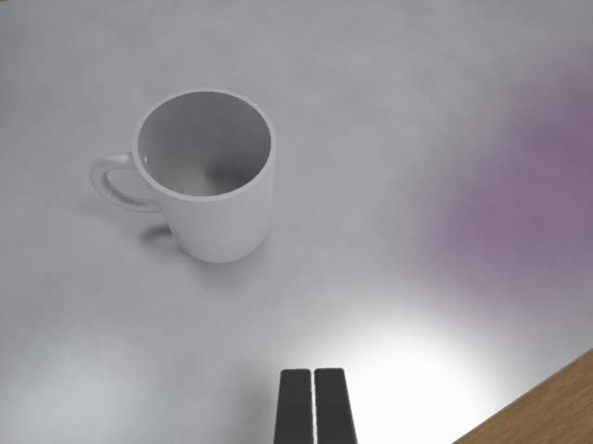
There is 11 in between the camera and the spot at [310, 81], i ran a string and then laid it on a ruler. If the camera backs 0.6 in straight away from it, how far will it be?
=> 11.6 in
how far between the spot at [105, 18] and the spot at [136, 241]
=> 8 in
